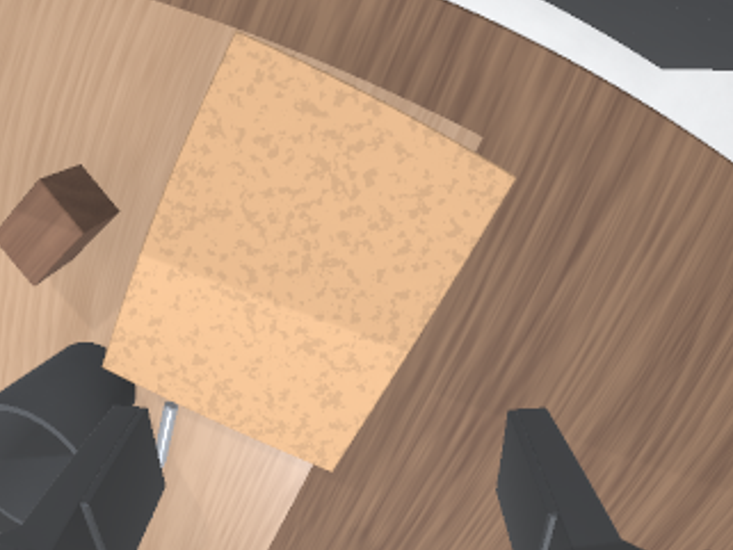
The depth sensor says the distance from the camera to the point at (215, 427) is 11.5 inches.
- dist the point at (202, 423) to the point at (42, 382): 3.8 inches
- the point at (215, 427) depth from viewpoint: 11.5 inches
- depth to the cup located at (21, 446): 9.5 inches
